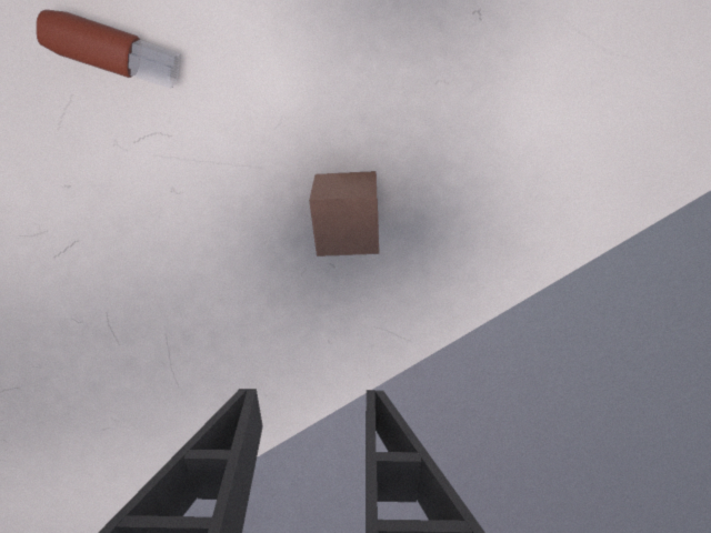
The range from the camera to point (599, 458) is 1336 mm.
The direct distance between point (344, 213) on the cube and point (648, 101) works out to 126 mm.
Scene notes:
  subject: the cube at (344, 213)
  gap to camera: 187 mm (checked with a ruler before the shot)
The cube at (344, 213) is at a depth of 187 mm.
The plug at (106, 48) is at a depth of 167 mm.
